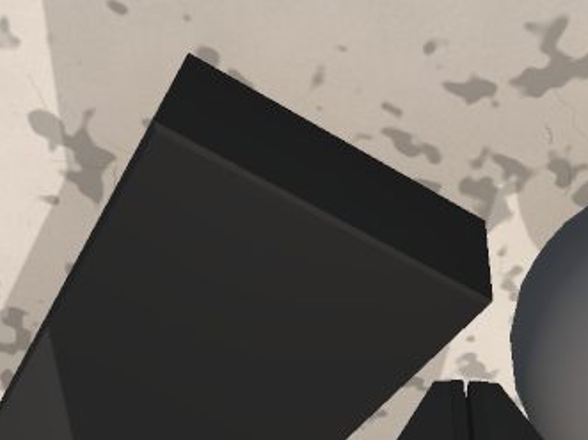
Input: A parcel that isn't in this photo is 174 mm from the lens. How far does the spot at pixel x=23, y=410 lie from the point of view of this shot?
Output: about 165 mm
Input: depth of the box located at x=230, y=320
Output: about 142 mm
